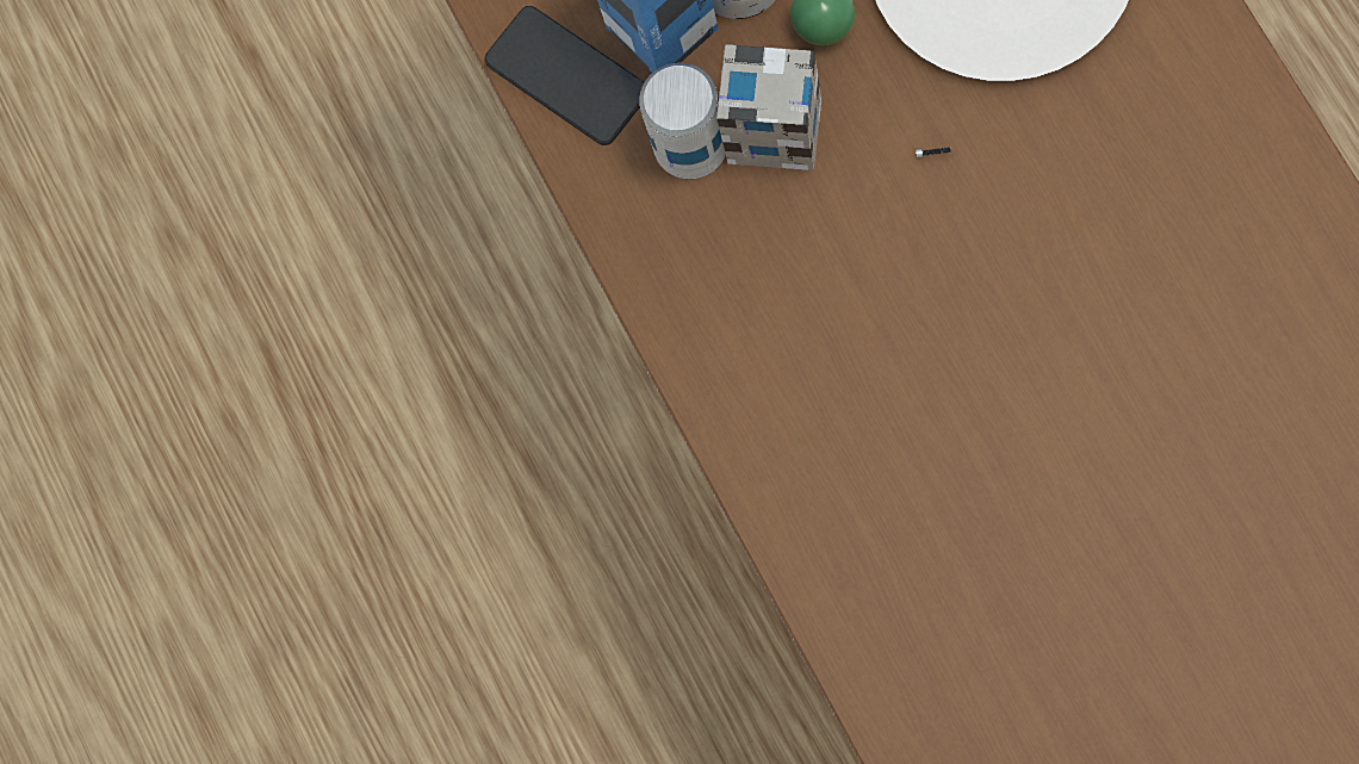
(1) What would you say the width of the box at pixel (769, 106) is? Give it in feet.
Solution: about 0.3 ft
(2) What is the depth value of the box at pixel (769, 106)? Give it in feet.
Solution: about 8.8 ft
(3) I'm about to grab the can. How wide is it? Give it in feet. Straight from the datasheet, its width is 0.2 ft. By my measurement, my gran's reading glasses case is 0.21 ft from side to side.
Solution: 0.2 ft
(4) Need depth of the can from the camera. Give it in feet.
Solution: about 9.1 ft
